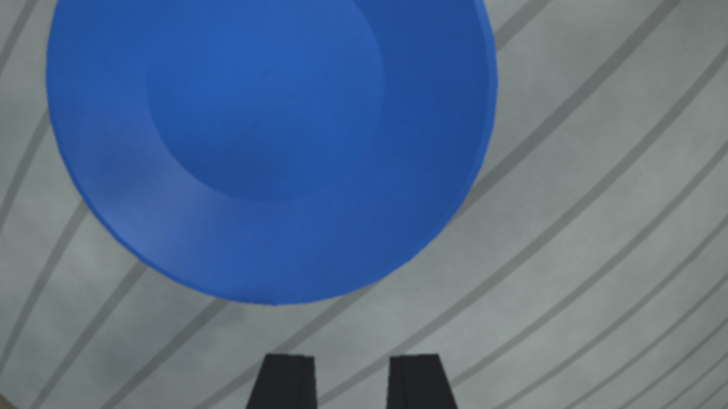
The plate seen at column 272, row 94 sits 15 cm from the camera.
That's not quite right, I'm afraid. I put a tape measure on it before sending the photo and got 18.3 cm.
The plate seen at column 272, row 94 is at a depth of 18.3 cm.
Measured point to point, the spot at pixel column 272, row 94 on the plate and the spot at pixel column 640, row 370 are 30.9 cm apart.
